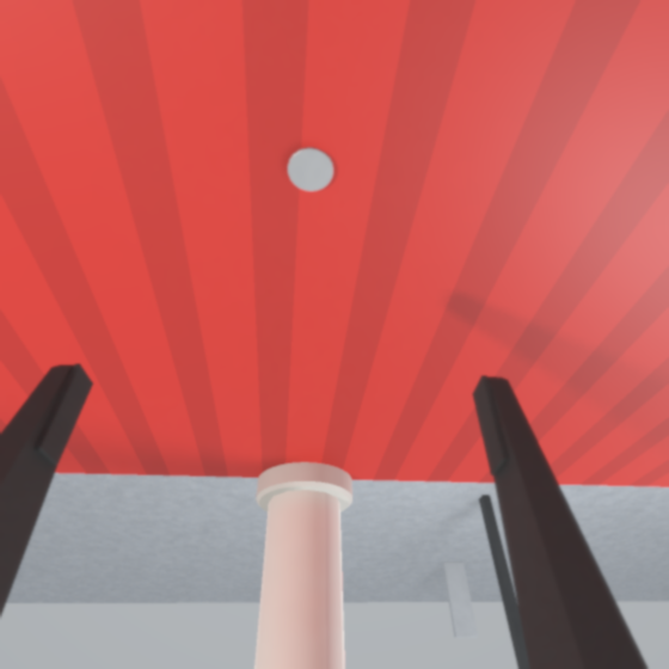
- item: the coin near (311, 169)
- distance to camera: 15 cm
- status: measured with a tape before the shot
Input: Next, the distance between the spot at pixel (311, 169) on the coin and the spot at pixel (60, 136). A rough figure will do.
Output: roughly 8 cm
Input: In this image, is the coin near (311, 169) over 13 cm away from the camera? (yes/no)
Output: yes
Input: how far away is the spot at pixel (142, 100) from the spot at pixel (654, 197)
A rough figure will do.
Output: roughly 18 cm
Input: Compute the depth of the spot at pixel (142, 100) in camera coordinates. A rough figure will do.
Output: roughly 13 cm
